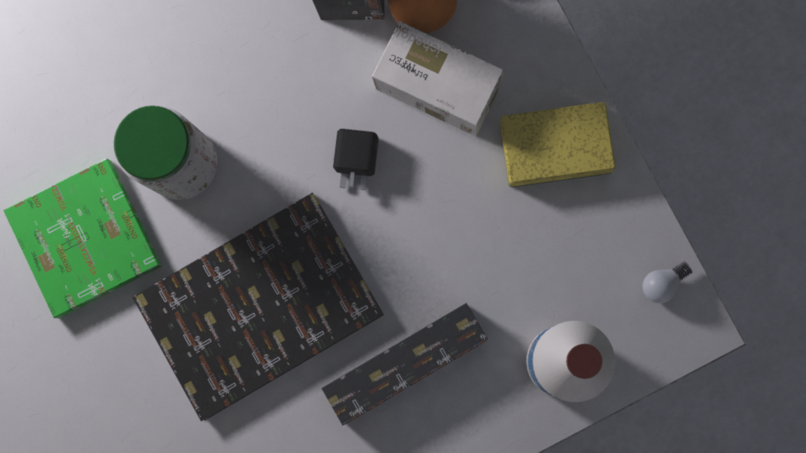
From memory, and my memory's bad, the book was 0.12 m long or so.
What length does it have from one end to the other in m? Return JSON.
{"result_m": 0.22}
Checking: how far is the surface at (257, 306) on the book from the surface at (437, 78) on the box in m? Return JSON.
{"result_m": 0.31}
